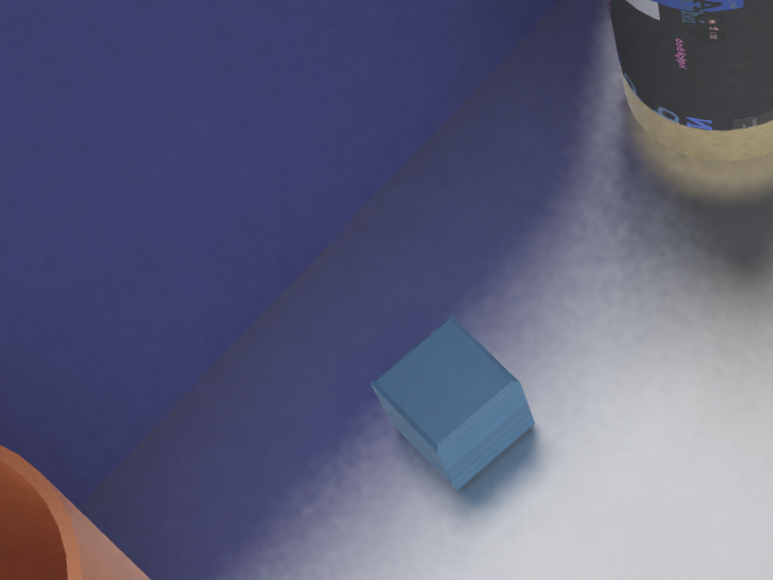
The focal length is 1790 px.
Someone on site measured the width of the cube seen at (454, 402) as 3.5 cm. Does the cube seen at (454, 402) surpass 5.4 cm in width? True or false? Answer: False
